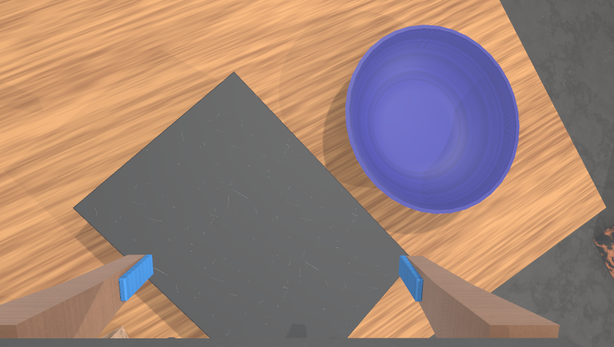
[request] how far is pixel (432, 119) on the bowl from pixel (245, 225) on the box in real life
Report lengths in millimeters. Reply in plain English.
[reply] Just about 195 millimeters.
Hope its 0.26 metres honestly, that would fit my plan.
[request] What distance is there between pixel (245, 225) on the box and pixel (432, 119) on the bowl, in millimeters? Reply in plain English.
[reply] roughly 195 millimeters
